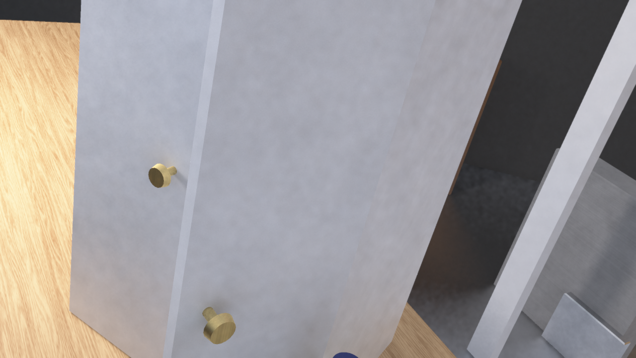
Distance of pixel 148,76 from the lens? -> 70.3 cm.
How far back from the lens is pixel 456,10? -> 58.2 cm.
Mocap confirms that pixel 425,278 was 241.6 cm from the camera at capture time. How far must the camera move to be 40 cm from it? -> 201.6 cm.
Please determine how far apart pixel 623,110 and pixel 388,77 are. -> 304.8 cm.
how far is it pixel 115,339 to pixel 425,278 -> 166.9 cm.
